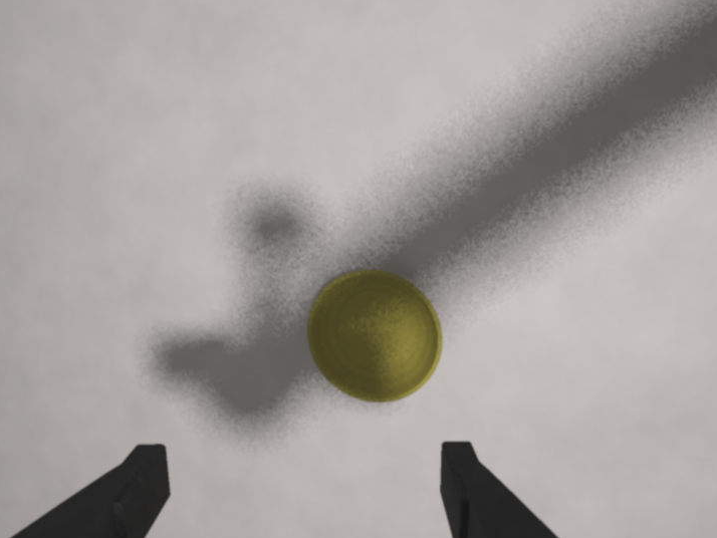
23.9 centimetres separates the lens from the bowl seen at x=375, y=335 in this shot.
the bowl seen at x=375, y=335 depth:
23.9 centimetres.
